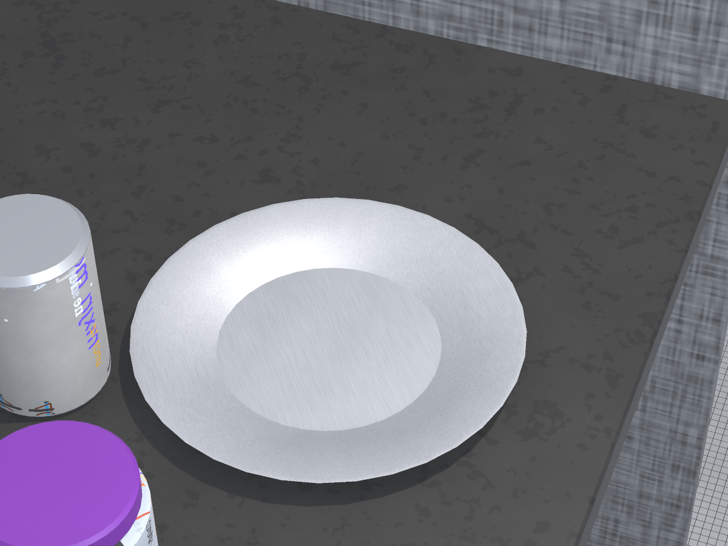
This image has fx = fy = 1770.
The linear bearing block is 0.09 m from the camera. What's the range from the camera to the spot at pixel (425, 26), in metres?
The camera is 1.33 m from the spot at pixel (425, 26).

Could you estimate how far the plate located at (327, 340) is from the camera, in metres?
1.04 m.

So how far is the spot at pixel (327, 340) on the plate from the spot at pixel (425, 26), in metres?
Approximately 0.37 m.

